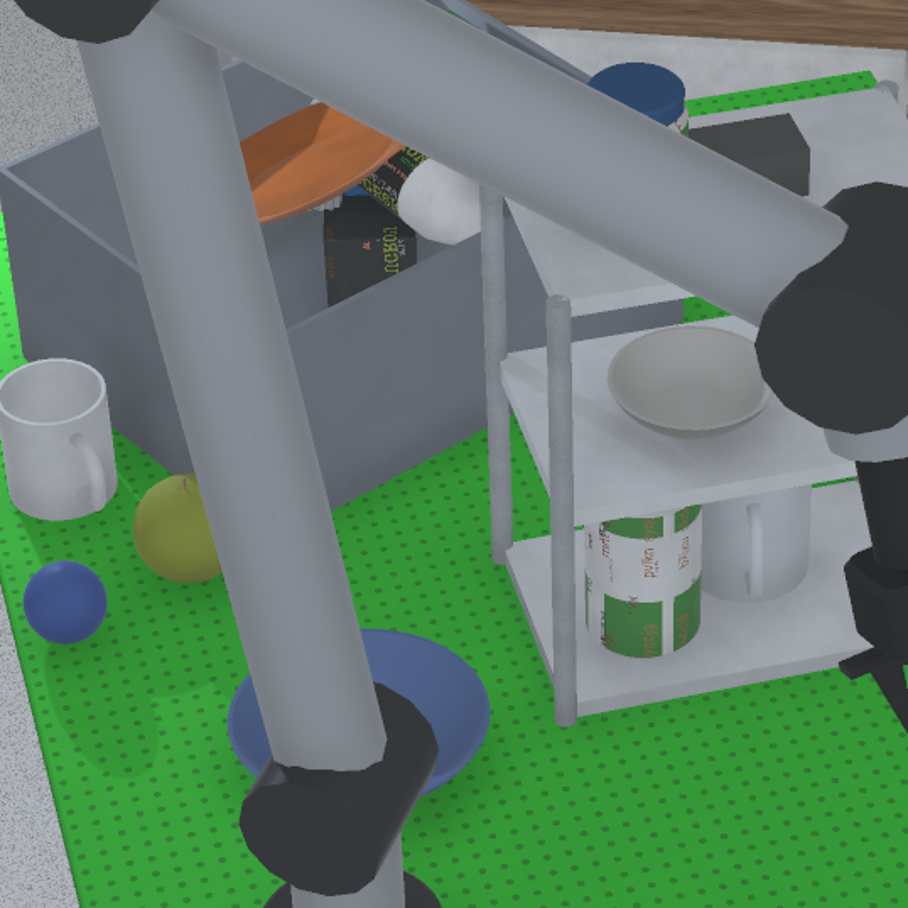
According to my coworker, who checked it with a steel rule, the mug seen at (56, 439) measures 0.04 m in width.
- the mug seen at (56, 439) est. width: 0.04 m
